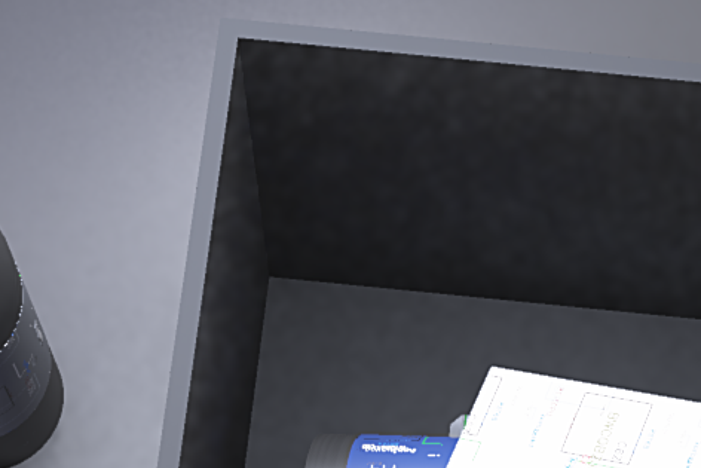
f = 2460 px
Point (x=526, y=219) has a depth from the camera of 889mm.
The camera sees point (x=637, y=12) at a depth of 1019mm.
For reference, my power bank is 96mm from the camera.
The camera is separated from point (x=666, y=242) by 895mm.
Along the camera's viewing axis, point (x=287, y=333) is 968mm out.
